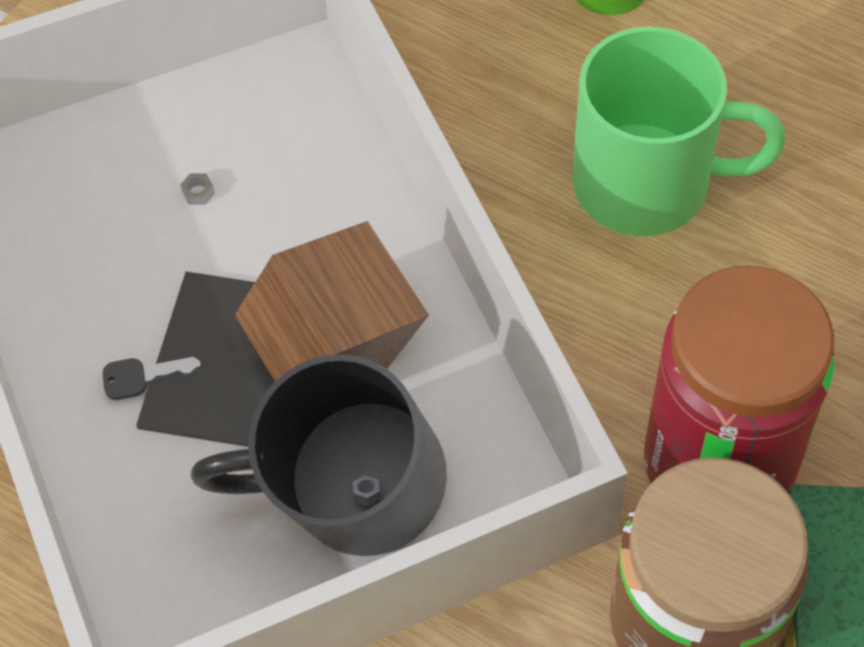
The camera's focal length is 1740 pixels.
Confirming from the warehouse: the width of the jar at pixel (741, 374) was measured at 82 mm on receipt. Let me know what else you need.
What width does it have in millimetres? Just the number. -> 82
